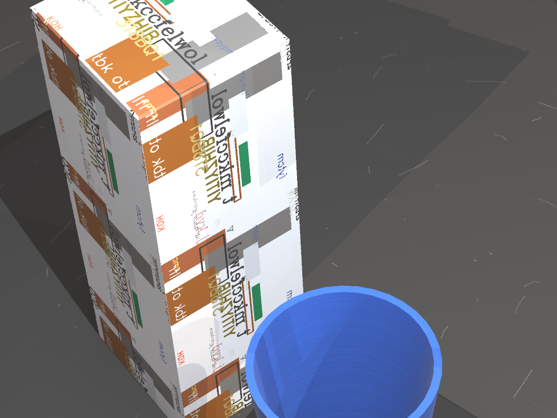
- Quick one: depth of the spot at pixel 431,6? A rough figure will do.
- 35 inches
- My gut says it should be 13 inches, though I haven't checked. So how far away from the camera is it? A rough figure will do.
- 35 inches
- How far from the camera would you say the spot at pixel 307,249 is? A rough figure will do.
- 31 inches
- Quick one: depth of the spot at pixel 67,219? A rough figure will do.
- 32 inches
